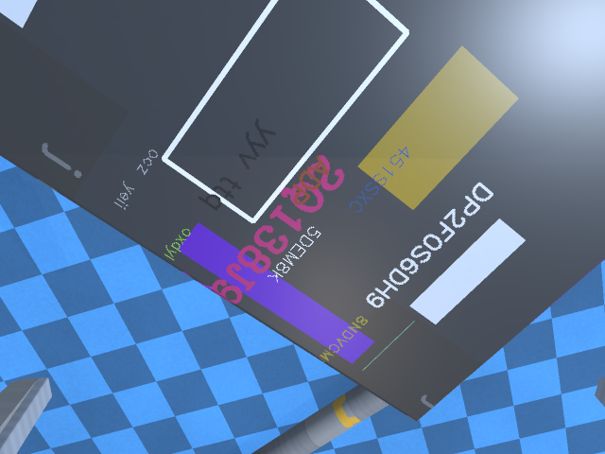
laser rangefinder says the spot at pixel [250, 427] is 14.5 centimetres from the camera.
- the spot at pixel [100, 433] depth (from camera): 14.4 centimetres.
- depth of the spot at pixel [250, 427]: 14.5 centimetres.
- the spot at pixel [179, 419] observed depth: 14.3 centimetres.
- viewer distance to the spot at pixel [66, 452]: 14.6 centimetres.
